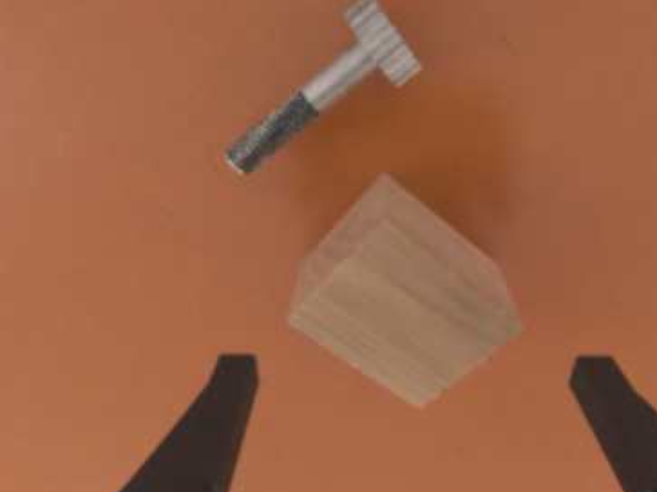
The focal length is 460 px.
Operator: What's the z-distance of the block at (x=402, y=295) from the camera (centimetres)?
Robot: About 10.1 cm from the camera.
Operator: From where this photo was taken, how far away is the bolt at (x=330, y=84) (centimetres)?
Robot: Estimated at 9.6 cm.
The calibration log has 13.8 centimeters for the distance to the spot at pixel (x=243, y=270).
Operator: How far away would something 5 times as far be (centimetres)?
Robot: It works out to 69 cm.
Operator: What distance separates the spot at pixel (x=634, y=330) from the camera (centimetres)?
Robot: Depth: 13.4 cm.
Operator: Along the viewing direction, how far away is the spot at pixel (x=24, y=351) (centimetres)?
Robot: The depth is 16.3 cm.
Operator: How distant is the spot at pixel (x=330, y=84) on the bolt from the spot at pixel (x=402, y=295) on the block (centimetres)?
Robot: 4.8 cm
